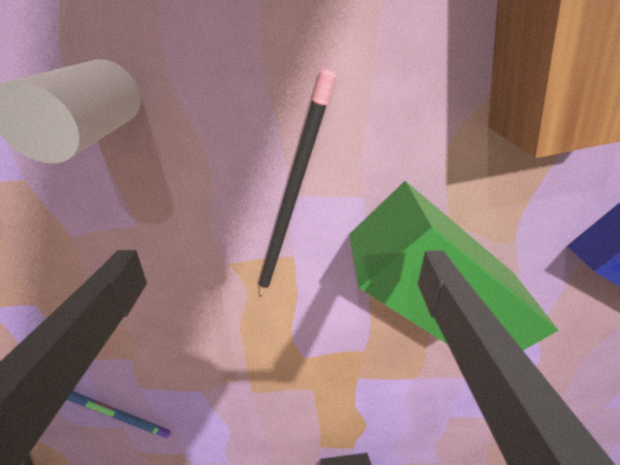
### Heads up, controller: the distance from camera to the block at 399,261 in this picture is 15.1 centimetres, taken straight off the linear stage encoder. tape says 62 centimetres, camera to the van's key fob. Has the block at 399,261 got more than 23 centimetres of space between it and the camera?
No

